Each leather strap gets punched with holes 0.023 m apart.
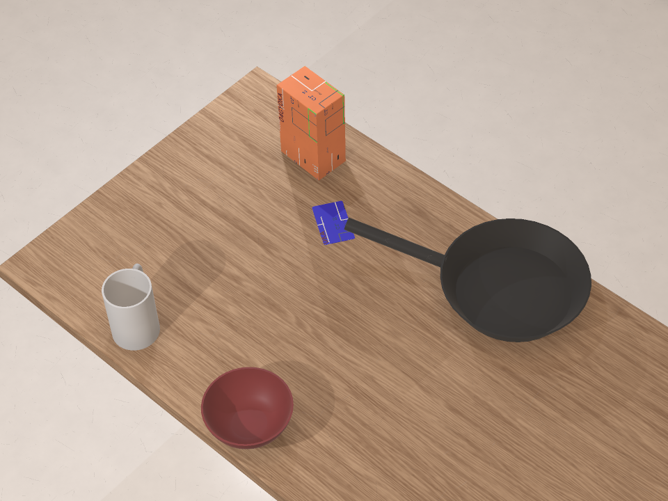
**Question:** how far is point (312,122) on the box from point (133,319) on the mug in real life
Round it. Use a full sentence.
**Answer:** The Euclidean distance from point (133,319) on the mug to point (312,122) on the box measures 0.5 m.

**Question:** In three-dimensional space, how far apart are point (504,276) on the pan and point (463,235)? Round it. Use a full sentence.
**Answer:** Measured in 3D, the distance from point (504,276) on the pan to point (463,235) is 0.1 m.

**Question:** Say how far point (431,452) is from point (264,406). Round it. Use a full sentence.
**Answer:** The vector from point (431,452) to point (264,406) has a length of 0.3 m.

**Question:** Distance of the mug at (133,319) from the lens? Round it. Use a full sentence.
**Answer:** The z-distance from the camera to the mug at (133,319) is 2.2 m.

